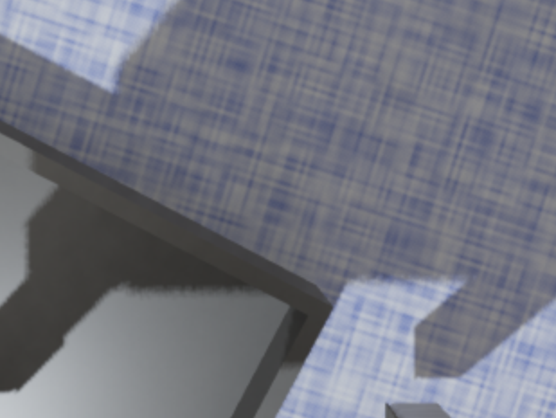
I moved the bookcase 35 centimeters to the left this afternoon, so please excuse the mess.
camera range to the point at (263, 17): 14.9 centimeters
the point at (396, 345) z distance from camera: 16 centimeters
